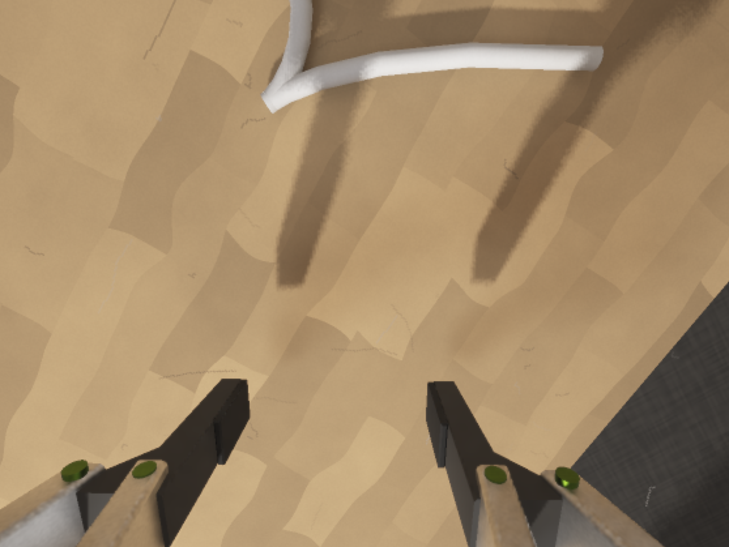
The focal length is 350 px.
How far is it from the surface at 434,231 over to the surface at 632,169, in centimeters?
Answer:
Estimated: 7.4 centimeters.
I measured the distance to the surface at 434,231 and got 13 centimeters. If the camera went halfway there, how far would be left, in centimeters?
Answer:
That would be 6.5 centimeters.
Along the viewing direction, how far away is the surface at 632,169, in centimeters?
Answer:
That's 12.6 centimeters.
